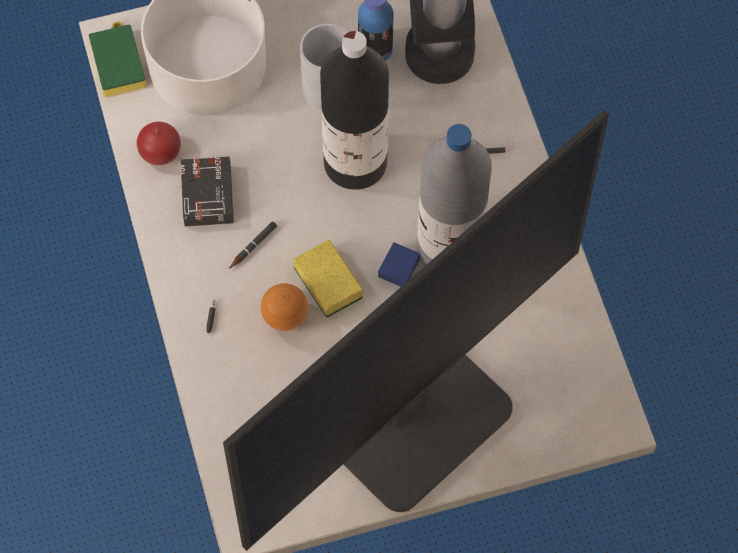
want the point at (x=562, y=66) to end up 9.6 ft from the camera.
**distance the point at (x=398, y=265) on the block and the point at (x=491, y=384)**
0.7 ft

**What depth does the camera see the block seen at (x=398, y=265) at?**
8.7 ft

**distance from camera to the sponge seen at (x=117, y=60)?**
9.1 ft

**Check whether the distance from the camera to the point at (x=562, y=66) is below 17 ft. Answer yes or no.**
yes

